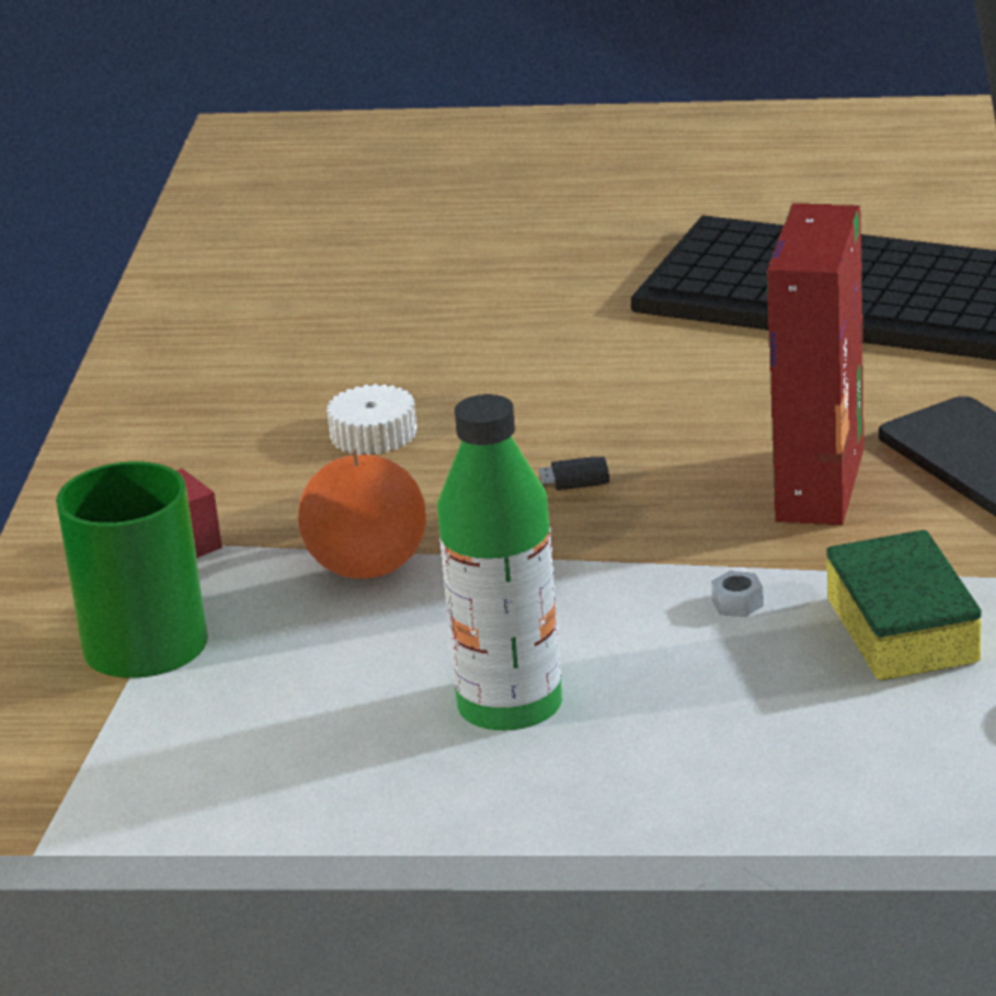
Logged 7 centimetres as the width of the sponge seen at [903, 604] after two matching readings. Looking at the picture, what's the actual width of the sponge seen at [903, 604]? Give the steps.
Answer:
Actual span: about 7.0 cm (your figure)
No estimate is needed, so the answer is 7.0 cm.
